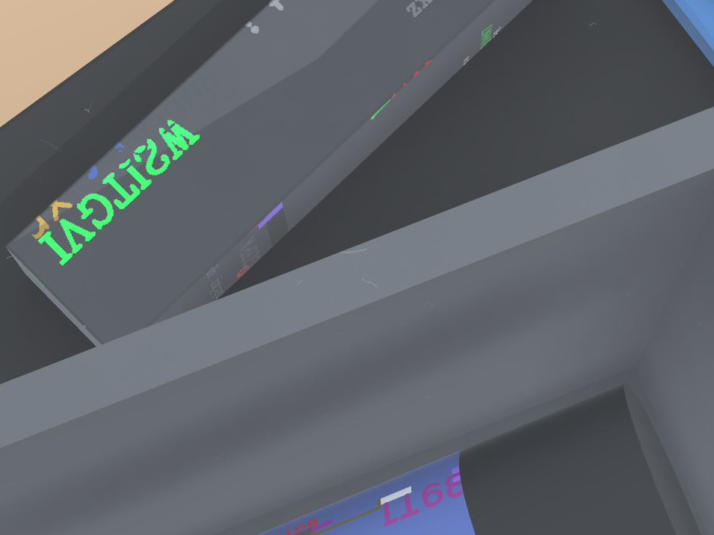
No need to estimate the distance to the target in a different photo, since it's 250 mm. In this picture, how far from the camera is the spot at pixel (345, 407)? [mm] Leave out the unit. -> 553
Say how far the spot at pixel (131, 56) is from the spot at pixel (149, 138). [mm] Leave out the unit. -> 53
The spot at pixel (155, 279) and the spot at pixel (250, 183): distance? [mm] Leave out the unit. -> 39
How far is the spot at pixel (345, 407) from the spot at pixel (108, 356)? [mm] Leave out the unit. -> 111
